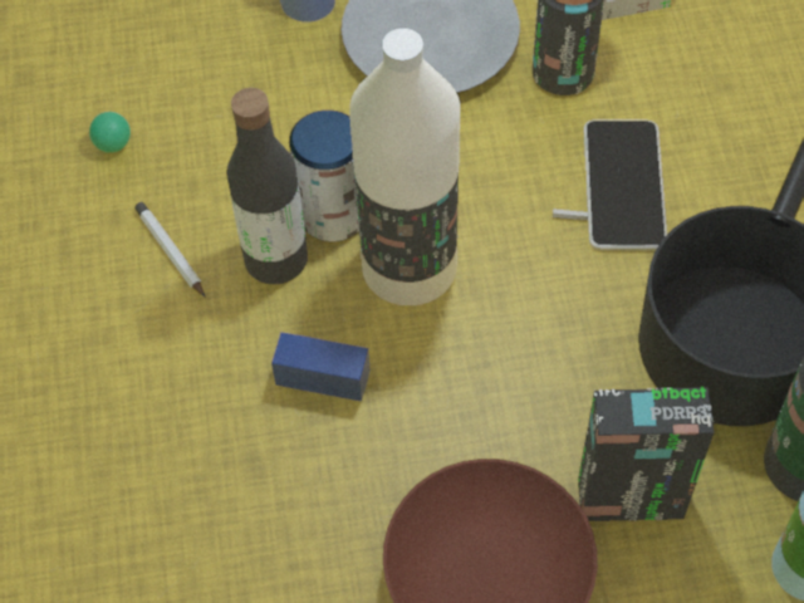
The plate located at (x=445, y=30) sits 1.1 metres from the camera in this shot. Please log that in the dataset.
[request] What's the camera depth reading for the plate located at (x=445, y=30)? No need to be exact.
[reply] 1.1 metres
